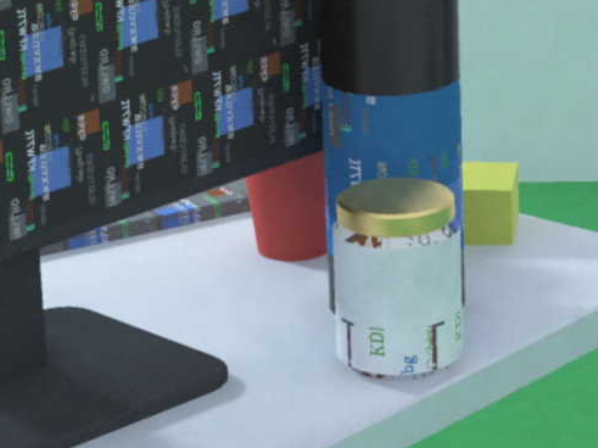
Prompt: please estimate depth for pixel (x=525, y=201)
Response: 5.06 meters

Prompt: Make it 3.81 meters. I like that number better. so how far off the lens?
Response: 5.06 meters

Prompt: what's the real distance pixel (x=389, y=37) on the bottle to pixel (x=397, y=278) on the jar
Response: 0.15 meters

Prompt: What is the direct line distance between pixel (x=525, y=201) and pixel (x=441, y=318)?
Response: 3 meters

